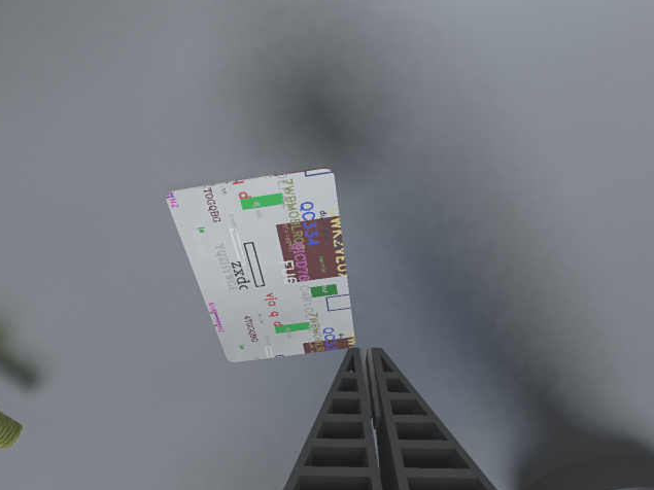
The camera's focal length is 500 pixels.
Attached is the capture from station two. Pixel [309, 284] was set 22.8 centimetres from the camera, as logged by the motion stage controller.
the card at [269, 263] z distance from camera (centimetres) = 21.8
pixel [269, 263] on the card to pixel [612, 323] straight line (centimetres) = 17.6
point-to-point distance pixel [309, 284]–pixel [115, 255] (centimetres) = 8.6
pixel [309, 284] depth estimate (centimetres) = 22.8
